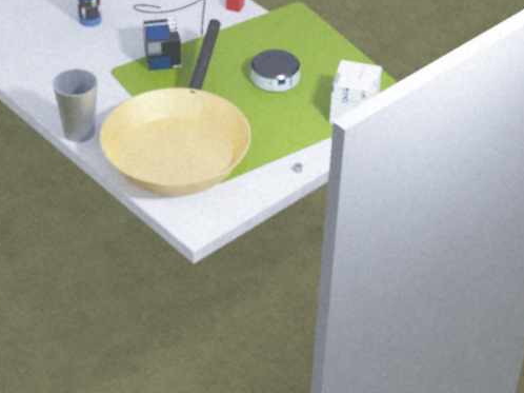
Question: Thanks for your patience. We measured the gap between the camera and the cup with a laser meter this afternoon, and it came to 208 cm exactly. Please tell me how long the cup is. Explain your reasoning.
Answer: Depth ≈ 208.0 cm (your figure)
Edges: (75, 69), (75, 141)
Apparent size = 141 - 69 = 72 px
Focal length ≈ 1280 px
Physical size = depth * apparent size / focal length = 208.0 * 72 / 1280 = 11.7 cm
